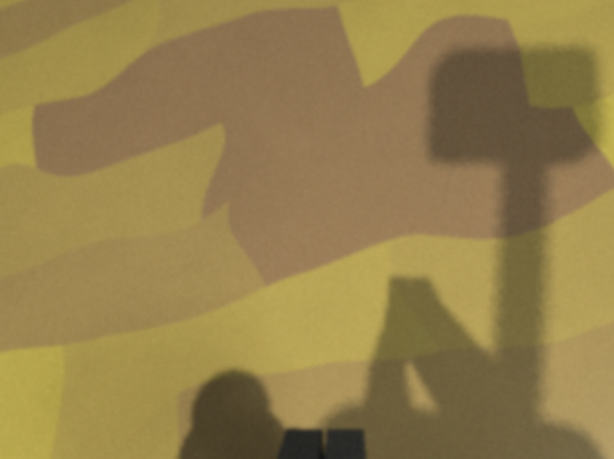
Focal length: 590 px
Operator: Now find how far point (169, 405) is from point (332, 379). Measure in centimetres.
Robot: About 7.1 cm, straight-line.
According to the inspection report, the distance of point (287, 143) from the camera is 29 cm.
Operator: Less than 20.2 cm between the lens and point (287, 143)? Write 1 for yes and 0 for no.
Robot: 0
